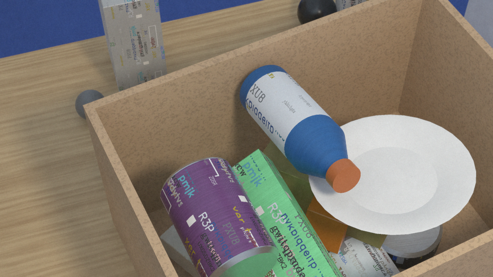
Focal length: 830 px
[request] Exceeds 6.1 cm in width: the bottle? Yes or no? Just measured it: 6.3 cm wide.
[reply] yes
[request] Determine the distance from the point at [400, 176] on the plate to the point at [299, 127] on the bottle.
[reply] around 13.1 cm
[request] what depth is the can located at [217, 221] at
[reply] around 80.6 cm
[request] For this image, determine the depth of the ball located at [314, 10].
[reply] around 123.8 cm
